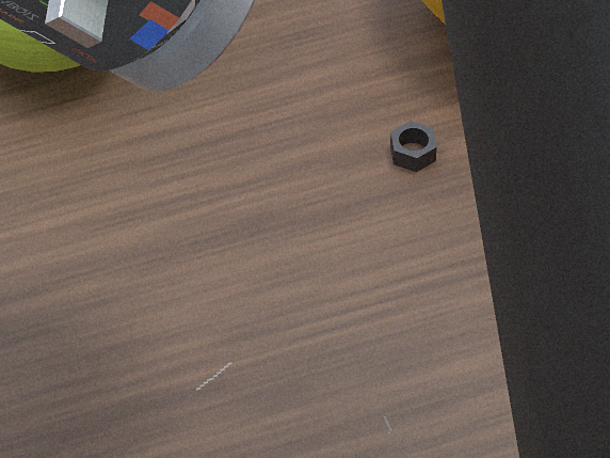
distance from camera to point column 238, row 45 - 118 cm.
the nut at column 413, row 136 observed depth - 115.4 cm.
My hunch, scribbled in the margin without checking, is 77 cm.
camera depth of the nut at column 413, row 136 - 115.4 cm.
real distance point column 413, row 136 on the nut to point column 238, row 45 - 6.6 cm.
